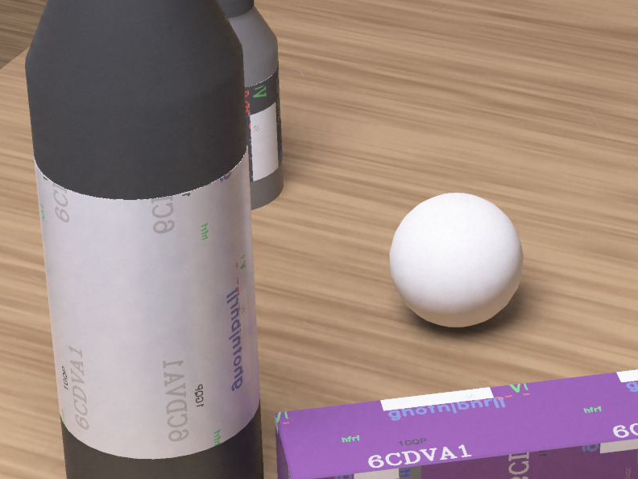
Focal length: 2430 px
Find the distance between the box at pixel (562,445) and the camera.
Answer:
The camera is separated from the box at pixel (562,445) by 90 cm.
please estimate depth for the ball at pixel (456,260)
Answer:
Relative to the camera, the ball at pixel (456,260) sits at a depth of 100.1 cm.
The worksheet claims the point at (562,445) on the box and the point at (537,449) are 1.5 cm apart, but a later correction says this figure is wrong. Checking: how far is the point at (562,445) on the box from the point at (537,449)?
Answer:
A straight line from the point at (562,445) on the box to the point at (537,449) would be 1 cm long.
